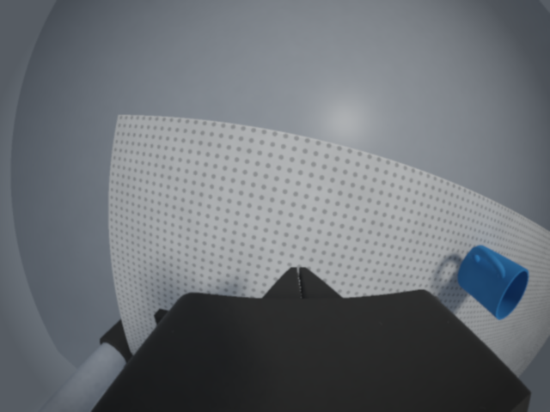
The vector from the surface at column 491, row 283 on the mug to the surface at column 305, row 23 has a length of 143 cm.
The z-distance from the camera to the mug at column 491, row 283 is 14 cm.
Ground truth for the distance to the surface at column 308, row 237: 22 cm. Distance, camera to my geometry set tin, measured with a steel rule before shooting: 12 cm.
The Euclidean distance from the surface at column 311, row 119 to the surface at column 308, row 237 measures 99 cm.
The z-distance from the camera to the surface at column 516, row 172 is 93 cm.
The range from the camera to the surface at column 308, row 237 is 22 cm.
